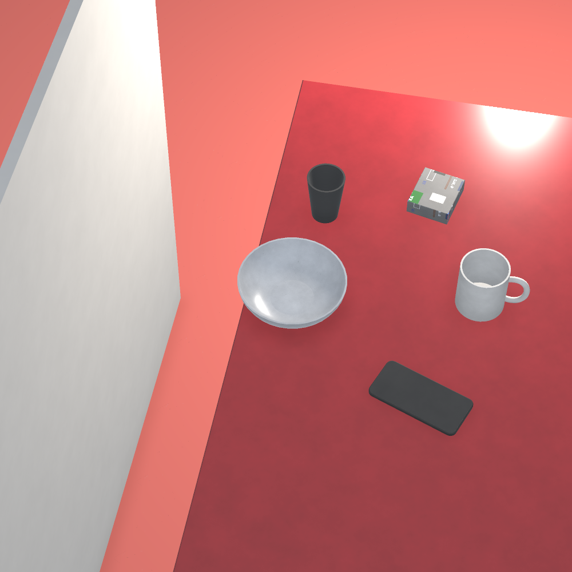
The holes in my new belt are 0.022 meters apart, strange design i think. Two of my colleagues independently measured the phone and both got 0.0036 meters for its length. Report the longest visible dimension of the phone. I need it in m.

I think there's been a mix-up: it looks like 0.16 meters, not 0.0036 meters.

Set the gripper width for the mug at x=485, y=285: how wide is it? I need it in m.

around 0.11 meters

